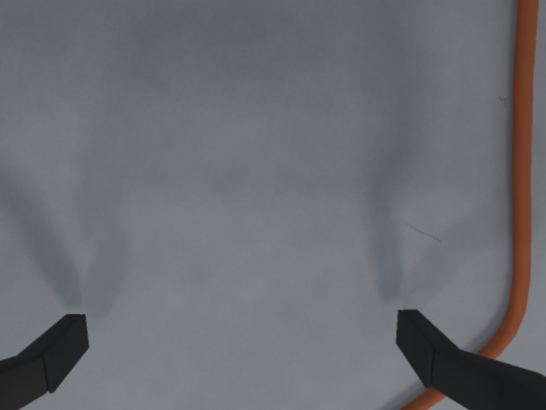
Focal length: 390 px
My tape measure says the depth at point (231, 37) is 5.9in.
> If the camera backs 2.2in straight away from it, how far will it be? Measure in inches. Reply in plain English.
That comes to 8.1in.
